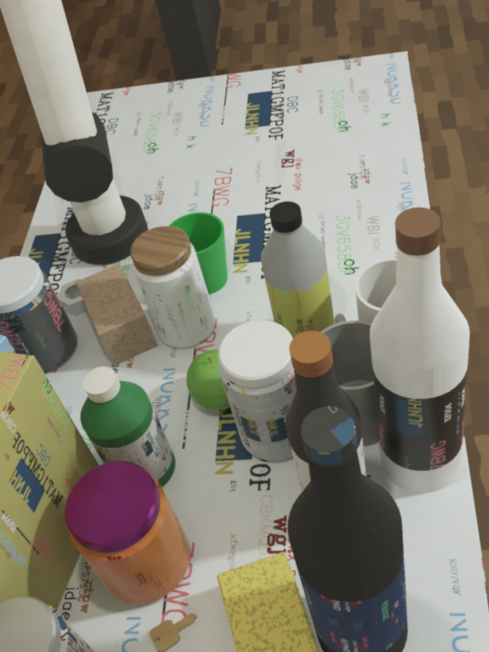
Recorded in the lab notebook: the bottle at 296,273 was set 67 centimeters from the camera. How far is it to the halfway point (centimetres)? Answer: 33.5
